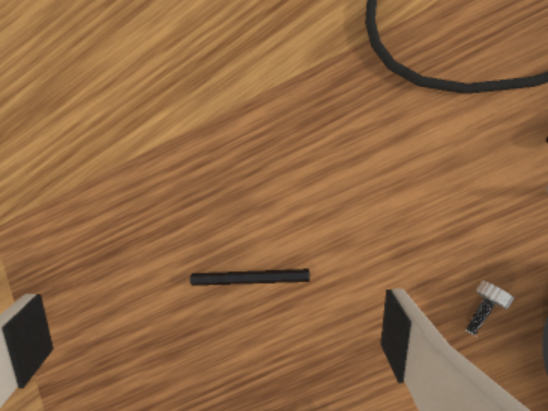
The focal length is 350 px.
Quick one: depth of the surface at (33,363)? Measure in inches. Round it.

Approx. 4 in.

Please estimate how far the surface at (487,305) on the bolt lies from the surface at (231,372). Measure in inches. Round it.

Approx. 5 in.

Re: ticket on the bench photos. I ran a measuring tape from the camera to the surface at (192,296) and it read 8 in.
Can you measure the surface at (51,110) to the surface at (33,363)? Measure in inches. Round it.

Approx. 7 in.

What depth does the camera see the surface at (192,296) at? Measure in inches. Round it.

8 in.

